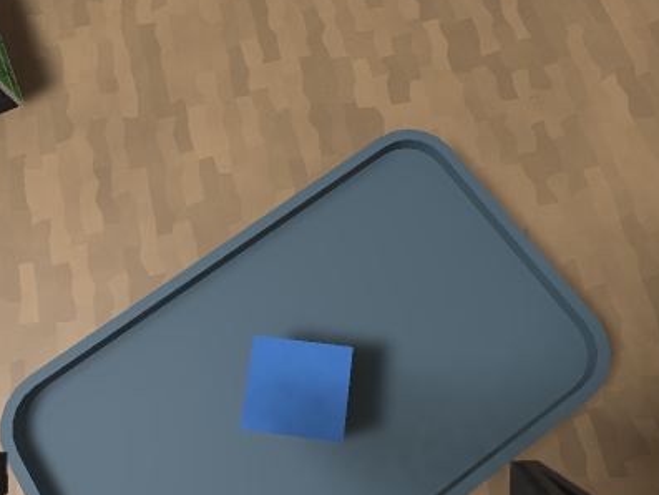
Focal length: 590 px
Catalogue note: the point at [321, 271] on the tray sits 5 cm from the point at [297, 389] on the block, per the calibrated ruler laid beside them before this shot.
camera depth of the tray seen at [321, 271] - 21 cm
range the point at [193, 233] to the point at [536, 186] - 13 cm
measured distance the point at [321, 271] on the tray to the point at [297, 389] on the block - 5 cm
